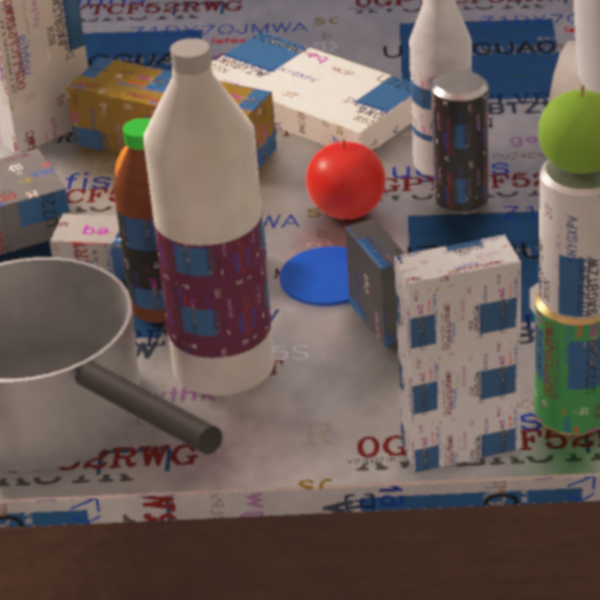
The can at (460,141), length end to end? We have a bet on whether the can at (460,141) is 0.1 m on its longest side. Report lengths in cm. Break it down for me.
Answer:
Distance from the camera ≈ 181.4 cm
Edge pixels: (460, 71), (460, 213)
Size in pixels = 213 − 71 = 142 px
Focal length ≈ 1900 px
Real size = distance from the camera × size in pixels / focal length = 181.4 × 142 / 1900 = 13.6 cm
